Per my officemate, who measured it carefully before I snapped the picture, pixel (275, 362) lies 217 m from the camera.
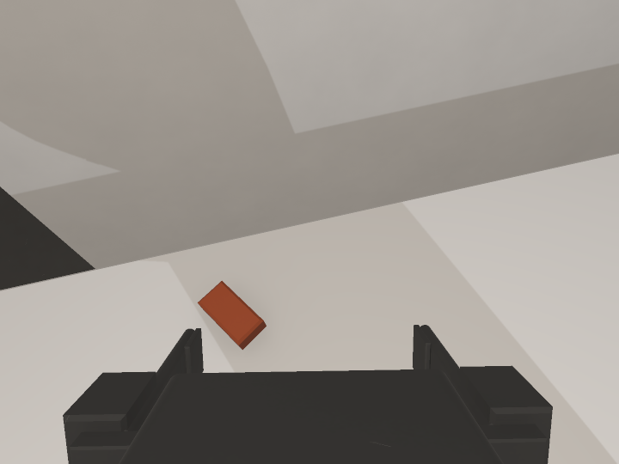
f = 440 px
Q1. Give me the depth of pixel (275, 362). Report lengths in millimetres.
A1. About 217 millimeters, going by the photo. Is 217 m a typo?

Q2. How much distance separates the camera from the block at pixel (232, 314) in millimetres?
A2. 220 millimeters.

